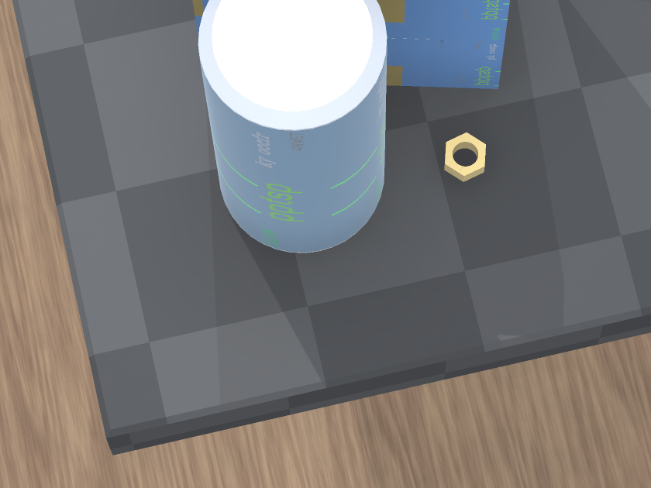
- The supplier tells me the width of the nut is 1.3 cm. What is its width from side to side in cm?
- 1.3 cm wide.
